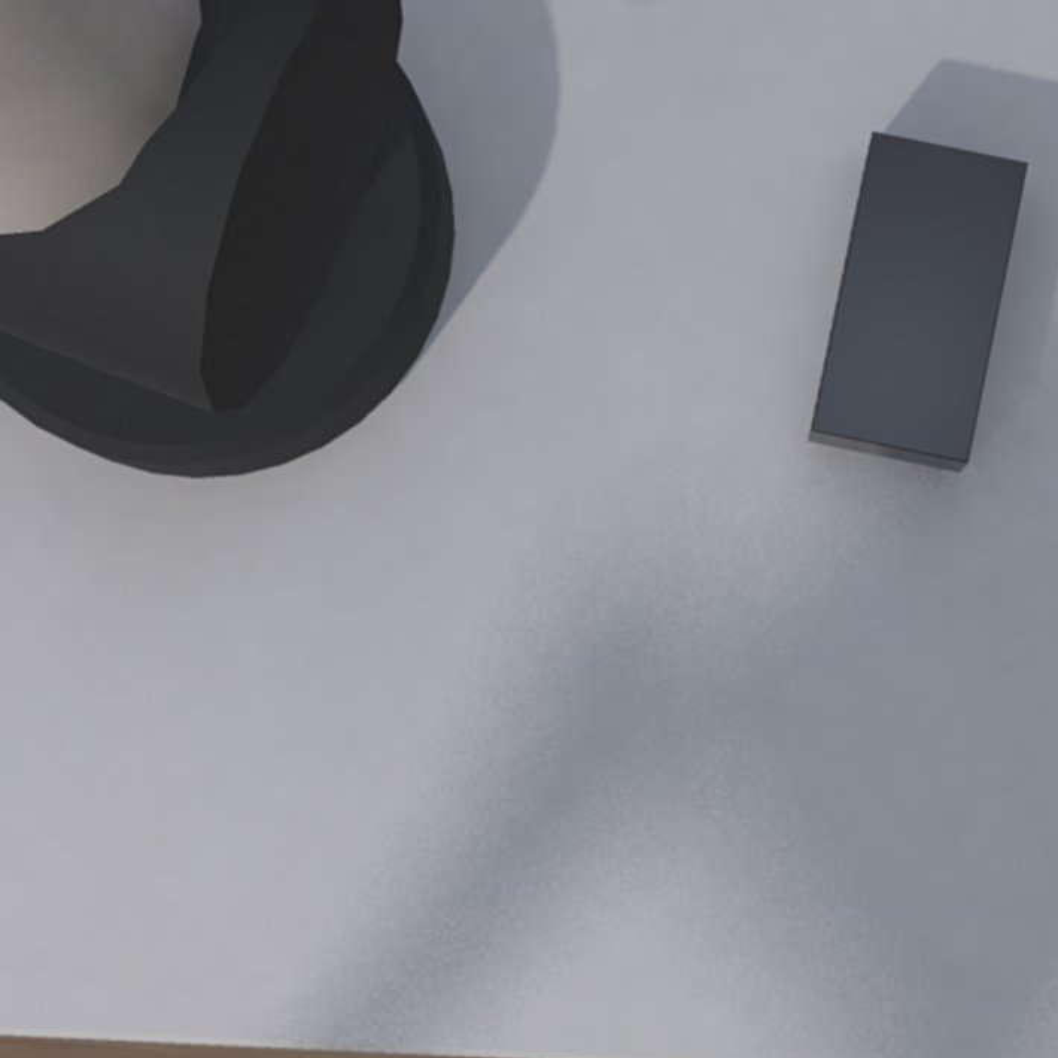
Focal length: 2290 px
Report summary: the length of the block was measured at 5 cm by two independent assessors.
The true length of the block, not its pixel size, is 5 cm.
